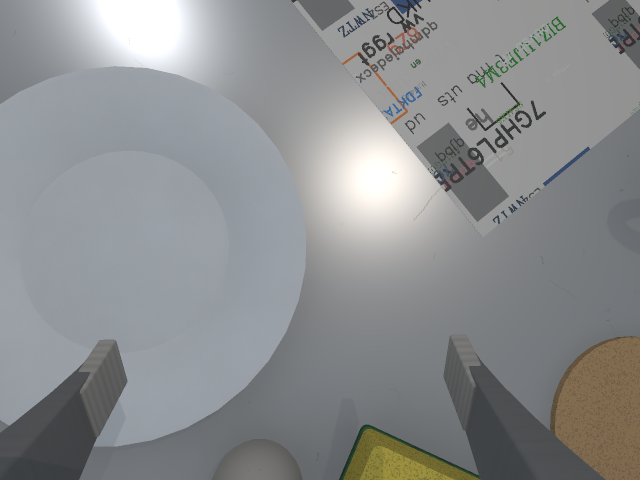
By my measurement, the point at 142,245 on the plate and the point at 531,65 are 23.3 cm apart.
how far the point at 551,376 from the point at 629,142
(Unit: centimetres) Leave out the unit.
13.8
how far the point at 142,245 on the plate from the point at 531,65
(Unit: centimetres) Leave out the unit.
23.3
